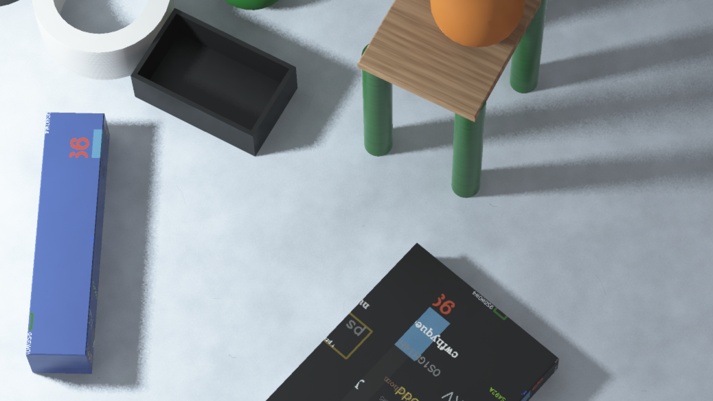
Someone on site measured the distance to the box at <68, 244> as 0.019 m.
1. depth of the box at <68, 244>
It looks closer to 1.93 m, so I'd double-check that 0.019 m.
